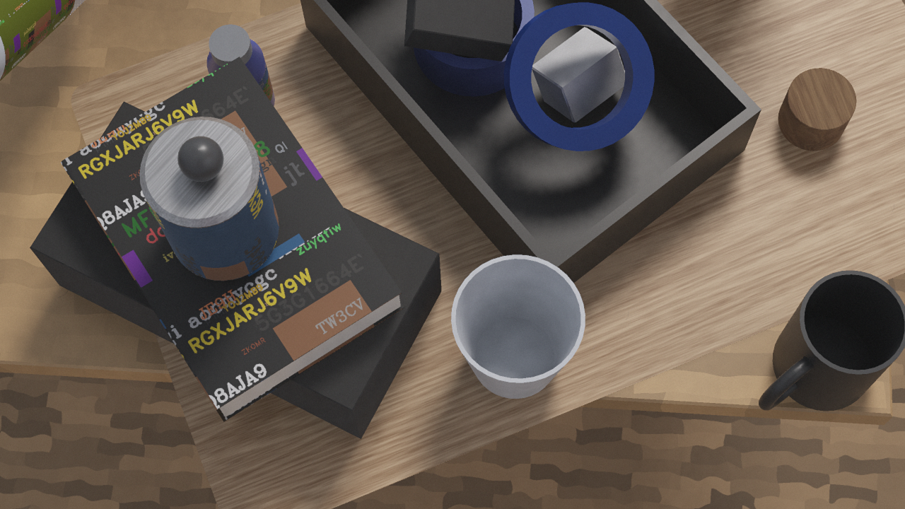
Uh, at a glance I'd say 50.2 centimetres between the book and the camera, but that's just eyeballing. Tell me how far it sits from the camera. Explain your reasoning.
True span ≈ 14.5 cm
Edges: (142, 291), (322, 177)
Apparent span = √((322 - 142)² + (291 - 177)²) = 213 px
Focal length ≈ 1560 px
Depth = focal length · true span / apparent span = 1560 · 14.5 / 213 = 106.2 cm
